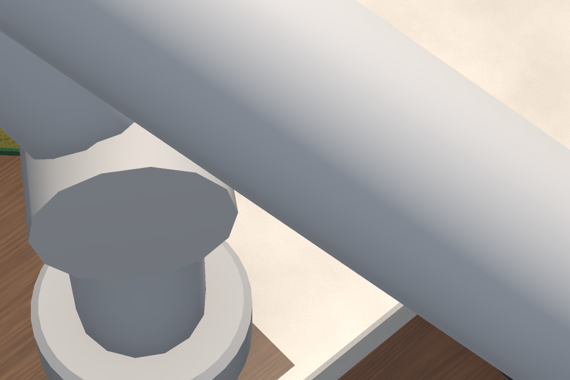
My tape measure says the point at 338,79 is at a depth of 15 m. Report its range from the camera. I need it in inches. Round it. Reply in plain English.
15 m can't be right. It looks like about 15 inches.
